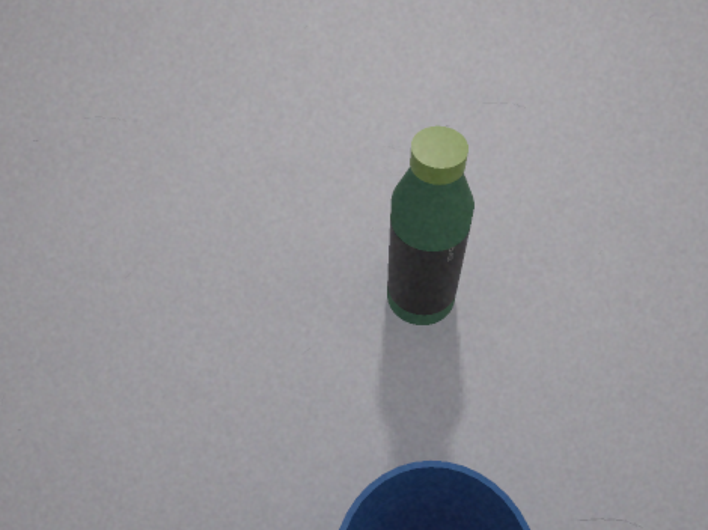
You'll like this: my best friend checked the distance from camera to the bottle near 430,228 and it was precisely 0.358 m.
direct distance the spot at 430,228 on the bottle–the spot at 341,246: 0.14 m.
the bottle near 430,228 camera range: 0.358 m.
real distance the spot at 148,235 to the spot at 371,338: 0.188 m.
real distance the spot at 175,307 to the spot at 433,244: 0.198 m.
